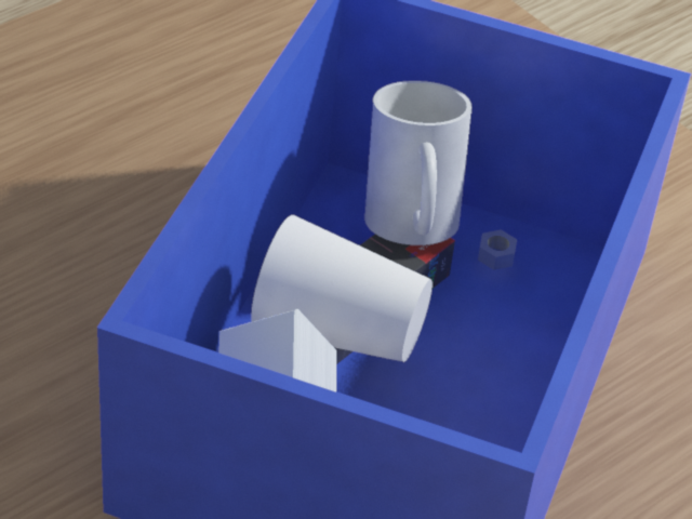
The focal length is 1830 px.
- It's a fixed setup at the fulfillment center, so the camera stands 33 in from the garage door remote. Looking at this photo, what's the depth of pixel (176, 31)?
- 59.7 in
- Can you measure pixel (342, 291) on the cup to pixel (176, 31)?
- 16.9 in
